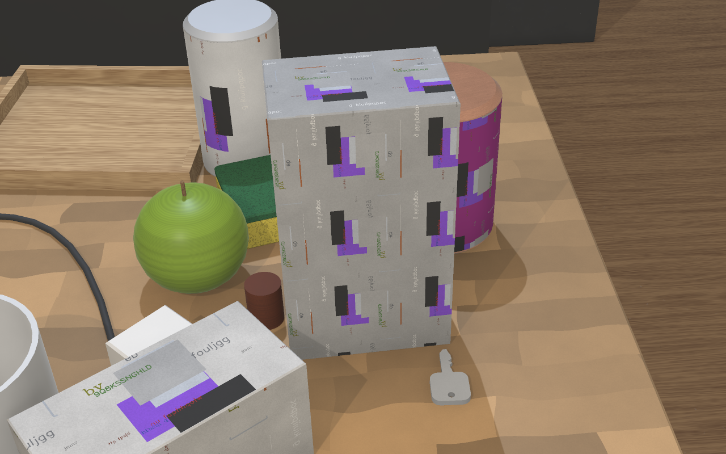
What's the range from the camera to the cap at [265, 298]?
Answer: 571 mm from the camera.
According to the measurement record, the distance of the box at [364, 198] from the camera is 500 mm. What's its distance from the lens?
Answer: The stated value is 500 mm.
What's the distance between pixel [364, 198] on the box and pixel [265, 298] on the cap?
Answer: Straight line: 109 mm.
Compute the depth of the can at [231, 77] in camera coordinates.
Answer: It's 657 mm away.
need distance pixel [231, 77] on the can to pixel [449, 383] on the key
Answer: It comes to 264 mm.
